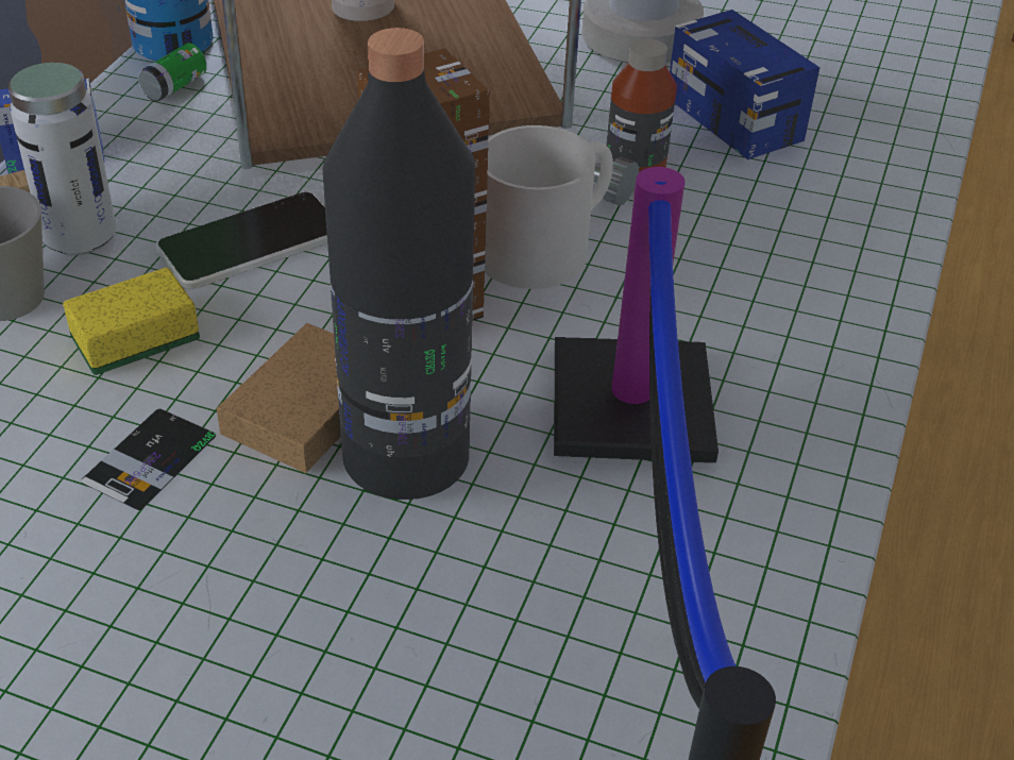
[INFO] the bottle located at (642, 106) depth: 44.4 inches
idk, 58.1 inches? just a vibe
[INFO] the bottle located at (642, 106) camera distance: 44.4 inches
